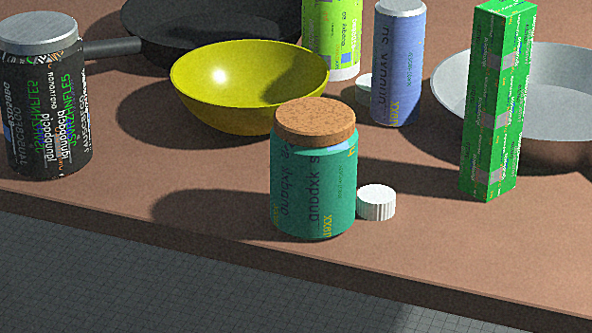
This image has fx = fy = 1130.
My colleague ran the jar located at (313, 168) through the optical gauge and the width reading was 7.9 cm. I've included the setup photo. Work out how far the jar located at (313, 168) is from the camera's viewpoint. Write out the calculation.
Physical span ~ 7.9 cm (your figure)
Endpoints: (270, 168), (356, 168)
Span in the image = 356 - 270 = 86 px
Depth = focal length * physical span / span in the image = 1130 * 7.9 / 86 = 103.8 cm
